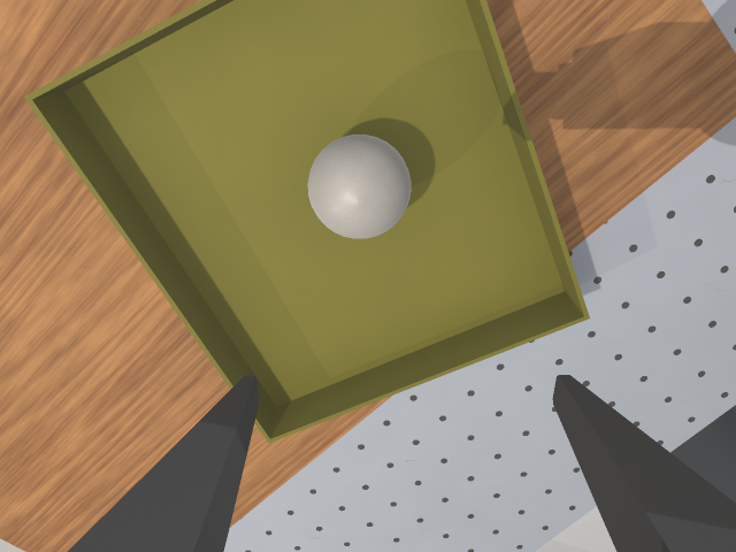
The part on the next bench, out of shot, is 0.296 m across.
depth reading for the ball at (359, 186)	0.275 m
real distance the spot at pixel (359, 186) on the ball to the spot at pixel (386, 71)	0.076 m
